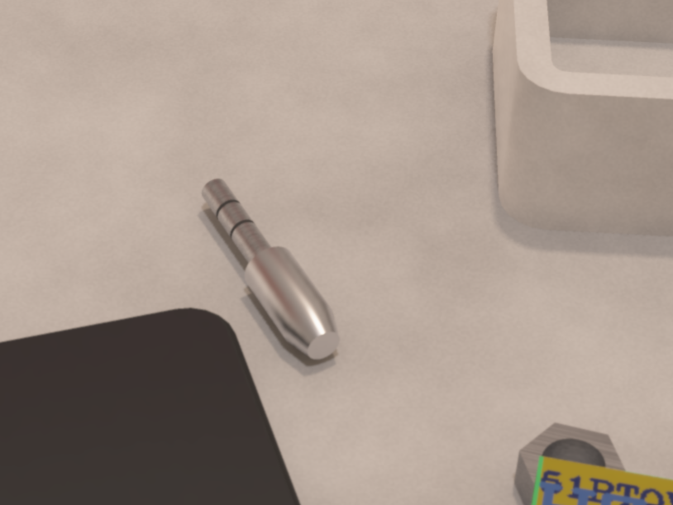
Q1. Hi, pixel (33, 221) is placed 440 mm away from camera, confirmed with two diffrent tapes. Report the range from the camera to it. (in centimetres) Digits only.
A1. 44

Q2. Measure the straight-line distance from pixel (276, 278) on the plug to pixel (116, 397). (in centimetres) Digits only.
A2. 4.6

